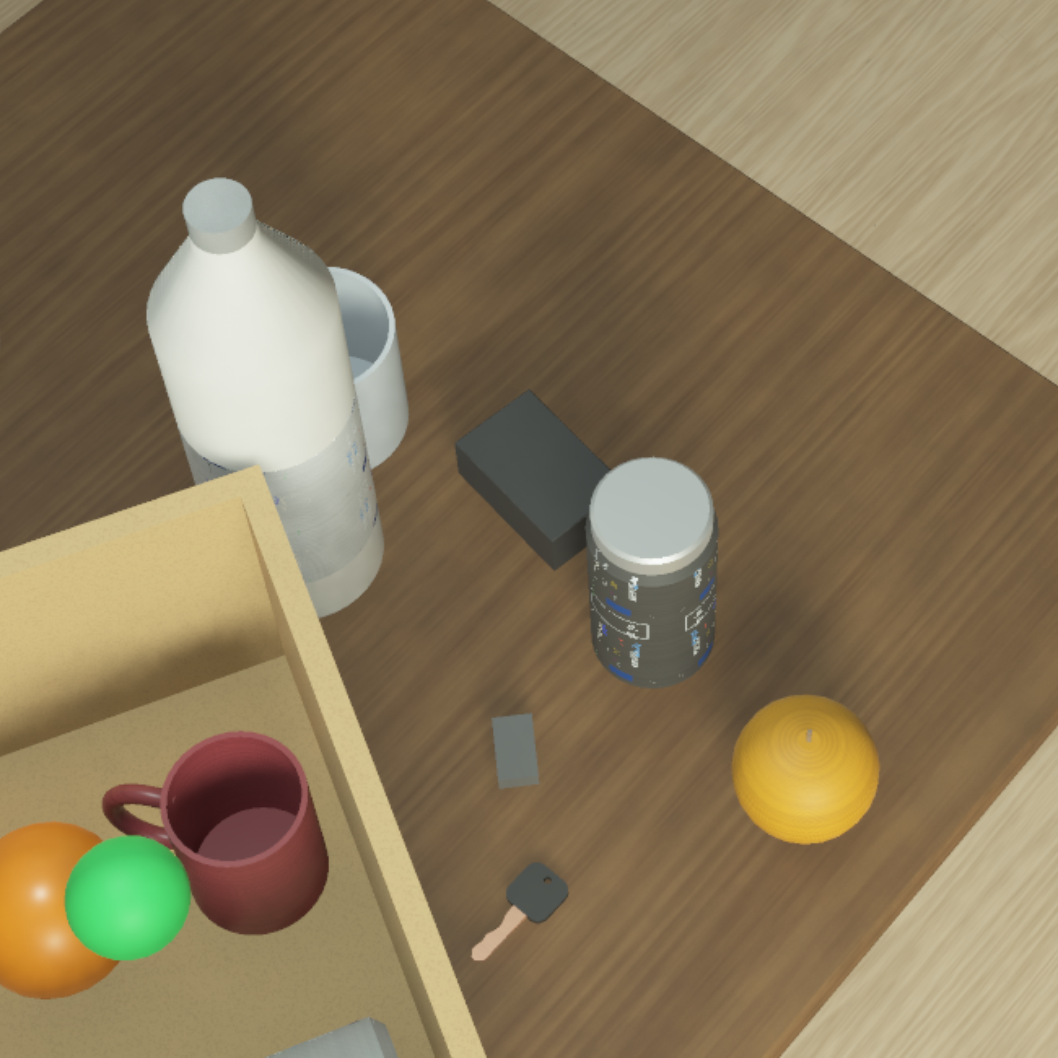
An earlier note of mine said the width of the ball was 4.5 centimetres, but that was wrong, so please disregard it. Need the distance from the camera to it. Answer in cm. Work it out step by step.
True size ≈ 5.5 cm
Edge pixels: (65, 897), (189, 897)
Size in the image = 189 - 65 = 124 px
Focal length ≈ 2590 px
Depth = focal length · true size / size in the image = 2590 · 5.5 / 124 = 114.9 cm
